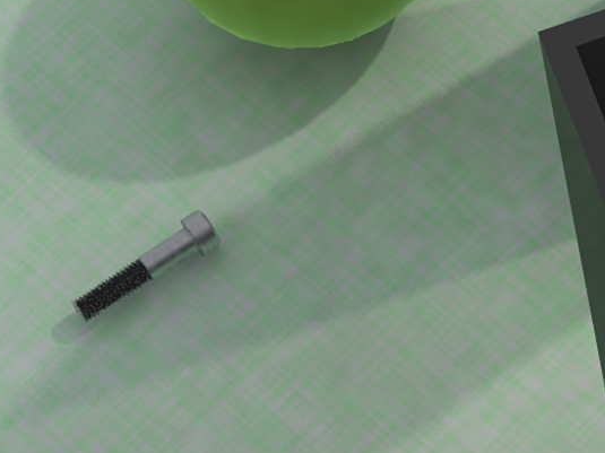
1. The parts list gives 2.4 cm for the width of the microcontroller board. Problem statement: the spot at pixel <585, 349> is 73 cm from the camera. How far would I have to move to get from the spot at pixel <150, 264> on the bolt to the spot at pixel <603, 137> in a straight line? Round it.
approx. 26 cm
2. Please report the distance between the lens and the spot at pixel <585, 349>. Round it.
73 cm
